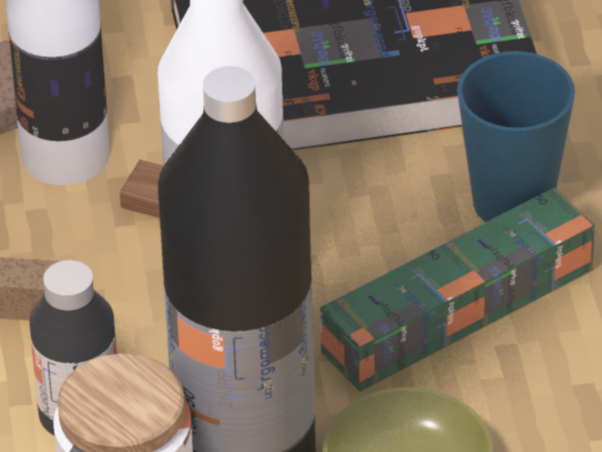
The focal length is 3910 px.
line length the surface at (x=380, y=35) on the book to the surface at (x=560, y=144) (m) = 0.2
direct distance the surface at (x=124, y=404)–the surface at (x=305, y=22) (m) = 0.4
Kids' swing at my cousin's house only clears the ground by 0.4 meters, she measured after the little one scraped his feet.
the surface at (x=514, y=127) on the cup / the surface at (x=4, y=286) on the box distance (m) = 0.3
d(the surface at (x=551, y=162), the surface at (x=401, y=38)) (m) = 0.2
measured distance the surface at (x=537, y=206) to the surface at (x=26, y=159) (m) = 0.3
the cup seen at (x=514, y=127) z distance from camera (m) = 2.5
